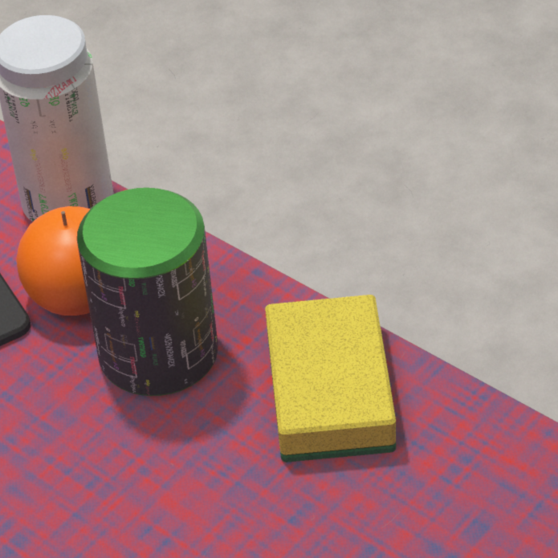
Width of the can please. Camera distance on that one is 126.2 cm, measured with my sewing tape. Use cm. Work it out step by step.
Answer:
Depth = 126.2 cm (as stated)
Edge pixels: (87, 302), (210, 281)
Size in pixels = sqrt((210 - 87)^2 + (302 - 281)^2) = 125 px
Focal length: about 1890 px
Actual size = depth * size in pixels / focal length = 126.2 * 125 / 1890 = 8.3 cm
